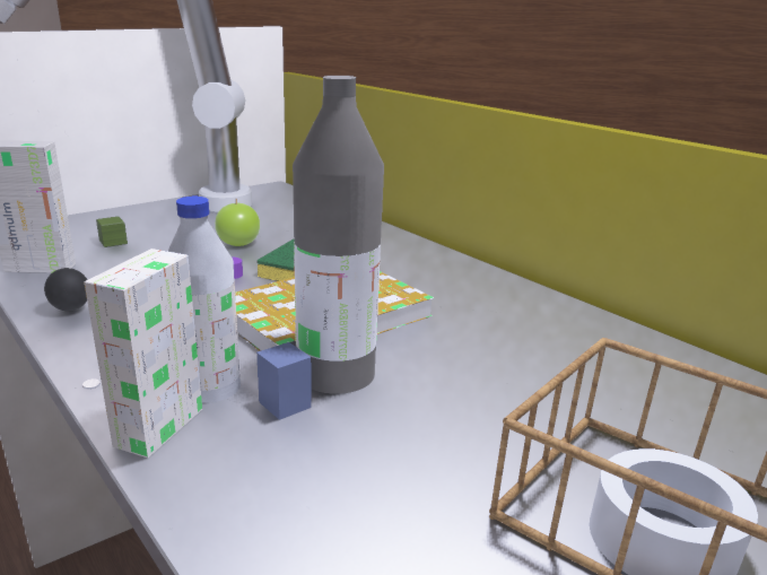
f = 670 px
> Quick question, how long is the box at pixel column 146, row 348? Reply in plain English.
The overall length of the box at pixel column 146, row 348 works out to 7 inches.
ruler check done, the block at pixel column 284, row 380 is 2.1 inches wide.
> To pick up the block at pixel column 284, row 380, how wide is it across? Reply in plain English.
For the block at pixel column 284, row 380, the width is 2.1 inches.
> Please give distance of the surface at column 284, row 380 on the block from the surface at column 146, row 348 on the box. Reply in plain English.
The segment joining the surface at column 284, row 380 on the block and the surface at column 146, row 348 on the box has a length of 5.5 inches.
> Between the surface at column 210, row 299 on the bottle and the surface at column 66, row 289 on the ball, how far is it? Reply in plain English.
The 3D distance between the surface at column 66, row 289 on the ball and the surface at column 210, row 299 on the bottle comes to 12.2 inches.
